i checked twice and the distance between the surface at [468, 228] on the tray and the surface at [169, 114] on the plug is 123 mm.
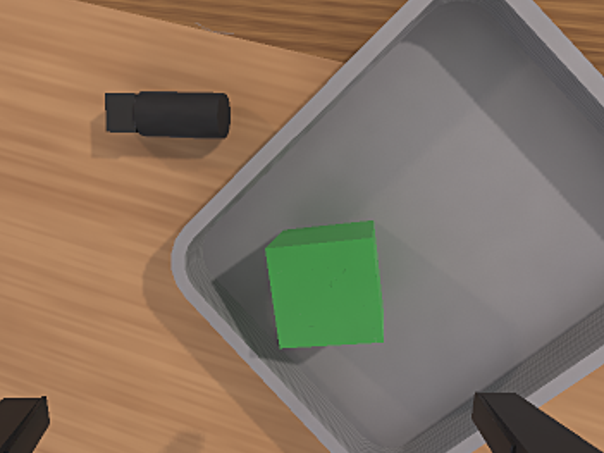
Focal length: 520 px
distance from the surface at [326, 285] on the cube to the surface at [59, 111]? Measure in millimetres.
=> ~142 mm.
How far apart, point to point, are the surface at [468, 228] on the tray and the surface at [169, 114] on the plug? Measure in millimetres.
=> 123 mm.
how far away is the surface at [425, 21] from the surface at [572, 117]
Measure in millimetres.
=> ~63 mm.
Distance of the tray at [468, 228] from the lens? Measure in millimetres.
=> ~205 mm.
